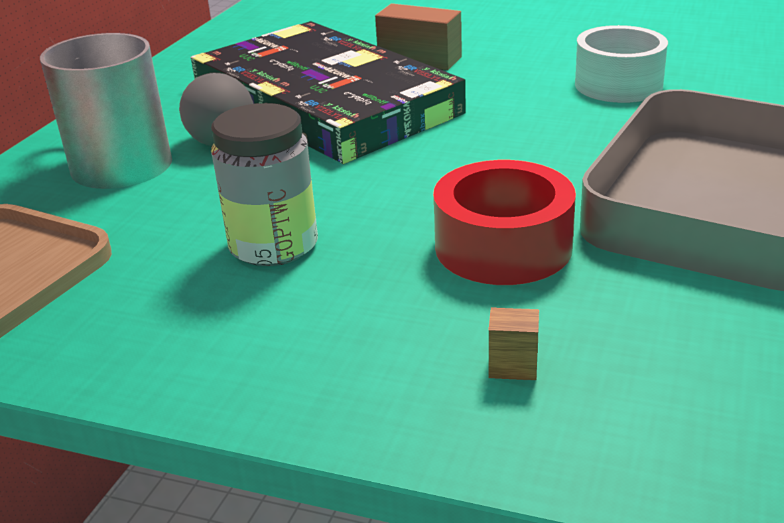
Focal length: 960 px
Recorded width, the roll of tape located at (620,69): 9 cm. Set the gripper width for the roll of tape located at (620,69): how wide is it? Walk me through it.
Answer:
True size ≈ 9.0 cm (as stated)
So the width is 9.0 cm.
